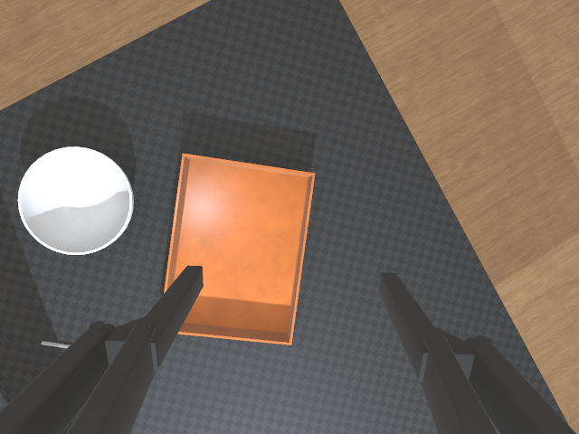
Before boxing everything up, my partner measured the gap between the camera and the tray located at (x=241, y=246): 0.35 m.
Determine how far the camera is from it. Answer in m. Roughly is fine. 0.35 m
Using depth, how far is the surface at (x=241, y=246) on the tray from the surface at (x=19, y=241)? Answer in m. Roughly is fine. 0.22 m
